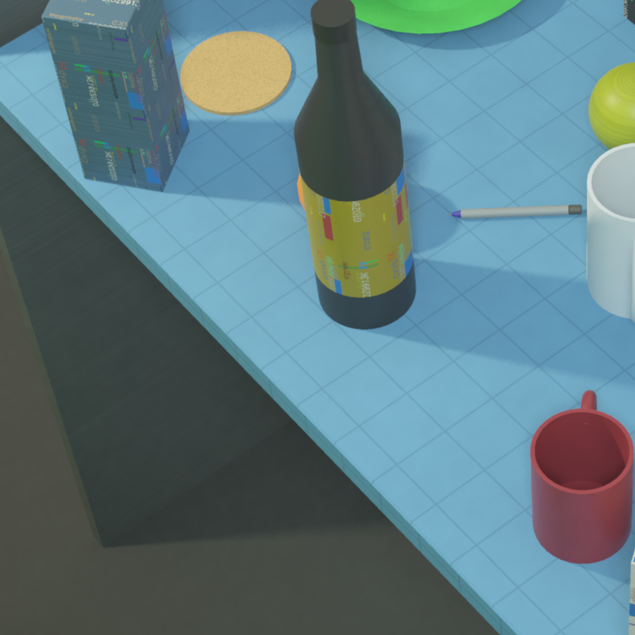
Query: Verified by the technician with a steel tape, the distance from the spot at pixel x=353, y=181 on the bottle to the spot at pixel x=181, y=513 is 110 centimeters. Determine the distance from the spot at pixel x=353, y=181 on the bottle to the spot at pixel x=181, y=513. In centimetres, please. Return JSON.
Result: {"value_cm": 110}
